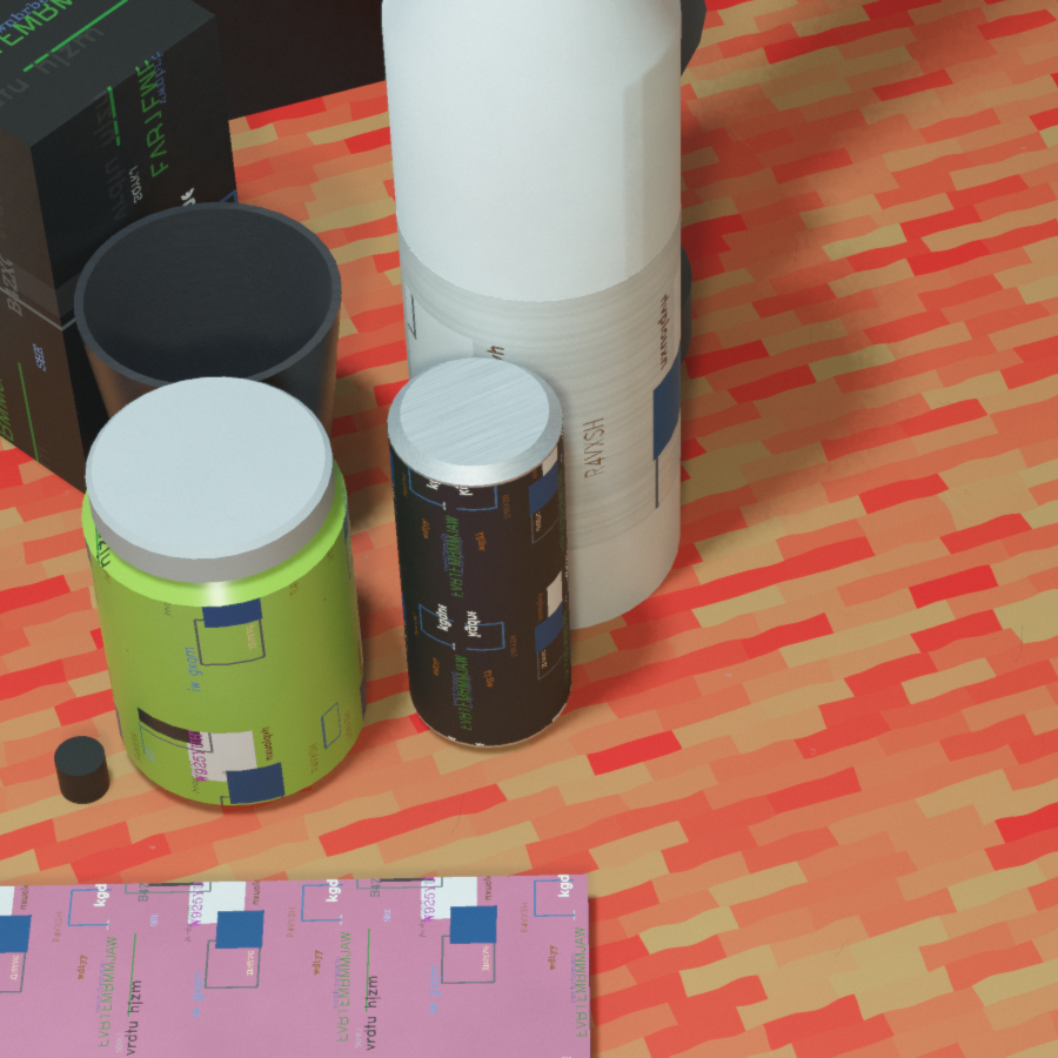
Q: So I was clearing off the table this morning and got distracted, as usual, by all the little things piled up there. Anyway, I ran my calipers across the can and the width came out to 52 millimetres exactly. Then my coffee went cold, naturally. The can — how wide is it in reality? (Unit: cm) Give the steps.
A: Actual span ≈ 5.2 cm, as given
No estimate is needed, so the answer is 5.2 cm.
